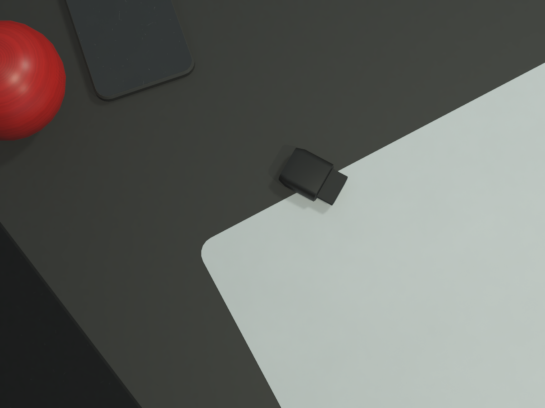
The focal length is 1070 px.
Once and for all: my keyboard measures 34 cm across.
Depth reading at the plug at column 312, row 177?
75.3 cm

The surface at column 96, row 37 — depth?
78.9 cm

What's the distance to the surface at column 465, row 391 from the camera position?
72.7 cm

